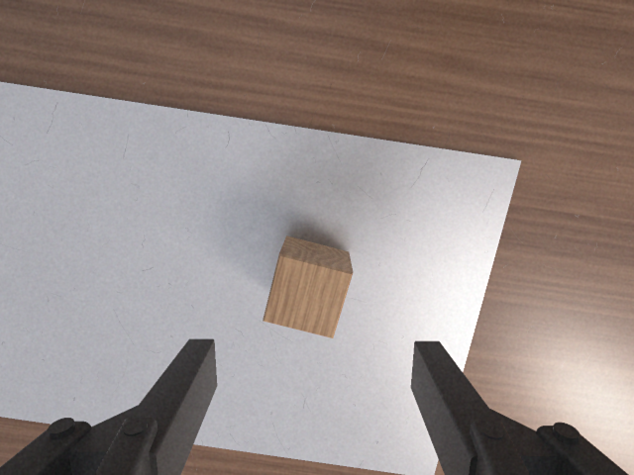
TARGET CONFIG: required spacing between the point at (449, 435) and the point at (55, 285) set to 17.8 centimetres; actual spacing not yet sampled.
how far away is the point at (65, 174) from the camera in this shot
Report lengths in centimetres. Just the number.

21.2

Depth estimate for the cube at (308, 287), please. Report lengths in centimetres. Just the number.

18.6

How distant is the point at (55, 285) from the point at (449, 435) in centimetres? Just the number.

23.7

